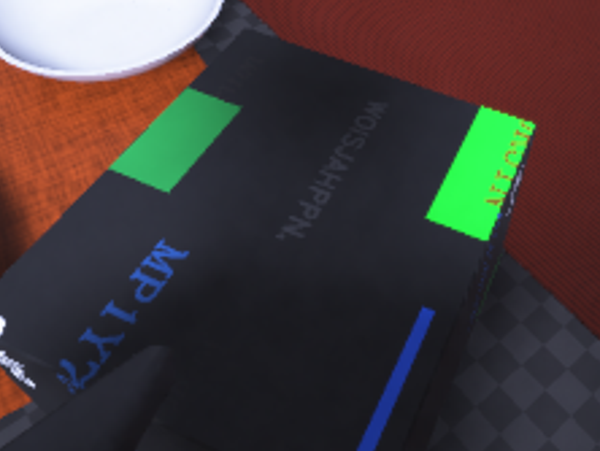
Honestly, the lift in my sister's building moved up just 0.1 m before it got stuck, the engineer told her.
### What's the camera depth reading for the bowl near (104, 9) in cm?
37.8

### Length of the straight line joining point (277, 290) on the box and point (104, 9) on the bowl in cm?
26.4

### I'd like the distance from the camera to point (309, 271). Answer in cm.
17.8

